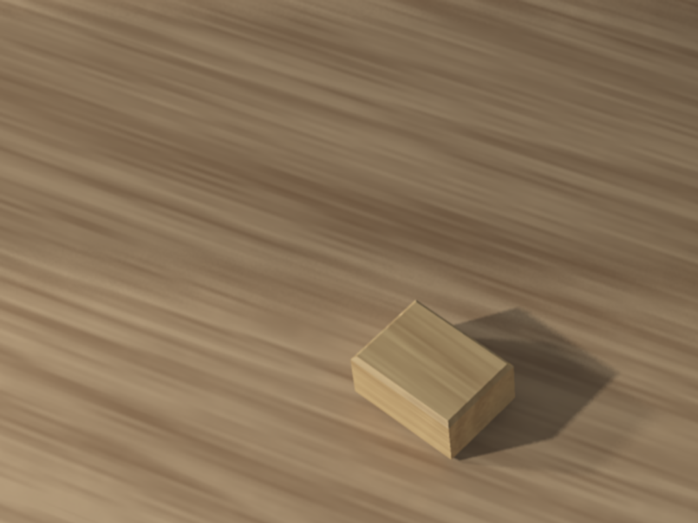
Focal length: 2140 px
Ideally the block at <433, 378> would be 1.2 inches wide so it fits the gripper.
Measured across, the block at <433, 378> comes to 1.5 inches.
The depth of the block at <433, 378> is 22.6 inches.
